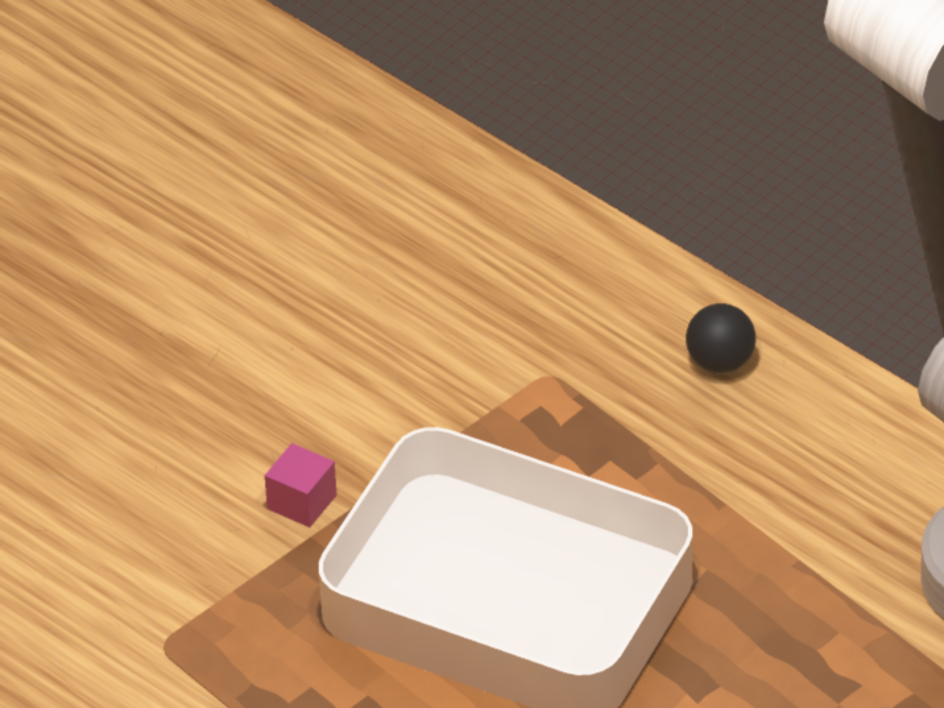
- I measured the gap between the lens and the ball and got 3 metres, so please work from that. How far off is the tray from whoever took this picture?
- 2.93 metres.
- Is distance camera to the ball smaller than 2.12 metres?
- No.
